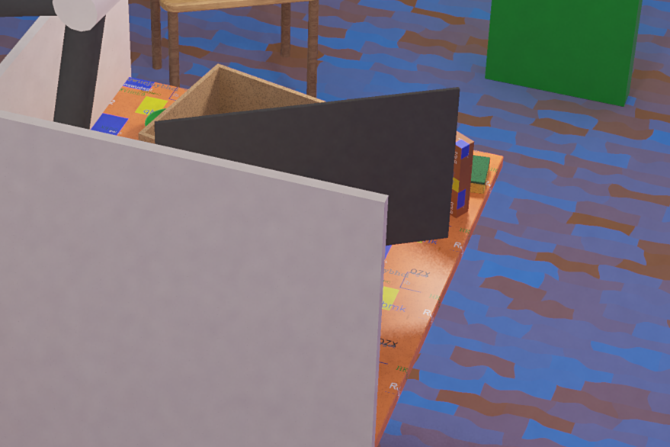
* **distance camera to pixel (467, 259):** 5.24 m
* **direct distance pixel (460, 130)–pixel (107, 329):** 2.25 m
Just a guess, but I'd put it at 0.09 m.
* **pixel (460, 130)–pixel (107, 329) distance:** 2.25 m
